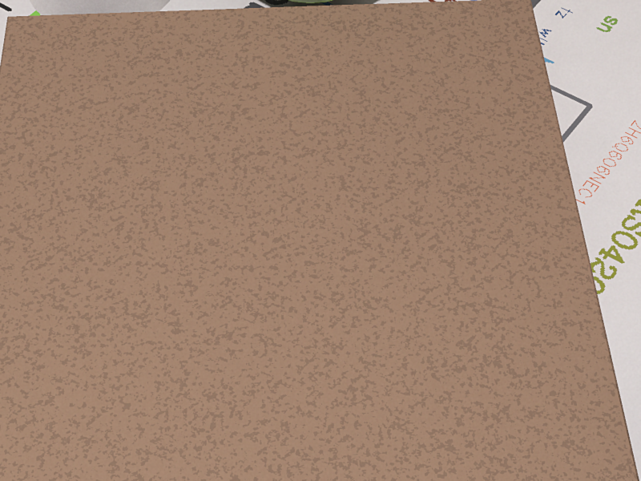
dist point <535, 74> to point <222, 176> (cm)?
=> 13.1 cm.
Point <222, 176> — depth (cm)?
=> 47.6 cm.
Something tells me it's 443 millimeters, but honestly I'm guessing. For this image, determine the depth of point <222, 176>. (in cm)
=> 47.6 cm.
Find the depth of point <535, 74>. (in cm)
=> 50.9 cm.
